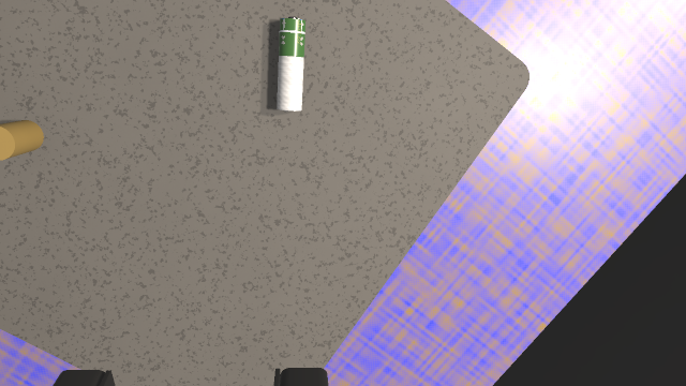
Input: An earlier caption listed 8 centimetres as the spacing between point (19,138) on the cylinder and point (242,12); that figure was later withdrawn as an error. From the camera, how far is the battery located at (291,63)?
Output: Around 29 centimetres.
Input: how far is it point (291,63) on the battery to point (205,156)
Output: Around 7 centimetres.
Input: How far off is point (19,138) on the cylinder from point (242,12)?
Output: Around 13 centimetres.
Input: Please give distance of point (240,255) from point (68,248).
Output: Around 10 centimetres.
